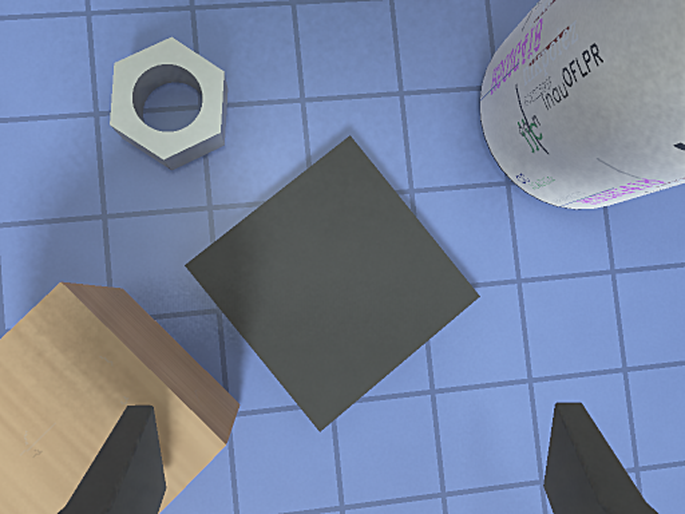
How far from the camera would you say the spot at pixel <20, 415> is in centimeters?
12
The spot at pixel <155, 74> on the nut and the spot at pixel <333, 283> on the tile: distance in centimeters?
6.7
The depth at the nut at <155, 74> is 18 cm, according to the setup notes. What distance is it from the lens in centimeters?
18
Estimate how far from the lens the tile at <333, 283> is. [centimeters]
18.6
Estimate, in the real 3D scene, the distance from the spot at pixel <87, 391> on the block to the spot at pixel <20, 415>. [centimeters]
1.3
